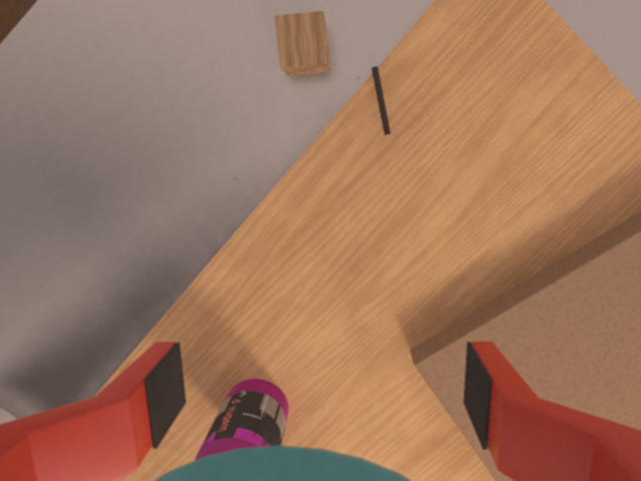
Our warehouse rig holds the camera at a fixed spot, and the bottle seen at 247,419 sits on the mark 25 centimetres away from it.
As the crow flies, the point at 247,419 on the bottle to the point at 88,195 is 16.8 centimetres.
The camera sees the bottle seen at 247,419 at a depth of 25 centimetres.
